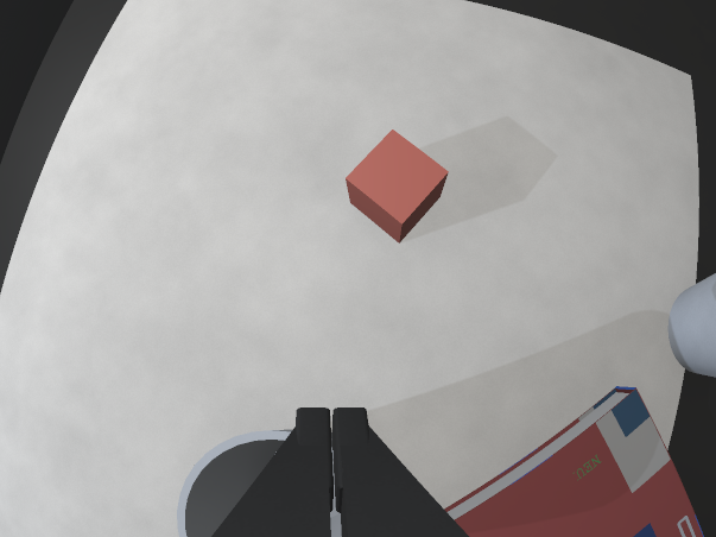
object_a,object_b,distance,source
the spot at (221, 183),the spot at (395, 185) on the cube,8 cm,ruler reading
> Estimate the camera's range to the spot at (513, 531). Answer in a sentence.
The depth of the spot at (513, 531) is 14 cm.
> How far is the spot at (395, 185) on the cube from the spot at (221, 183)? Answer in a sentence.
As the crow flies, the spot at (395, 185) on the cube to the spot at (221, 183) is 8 cm.
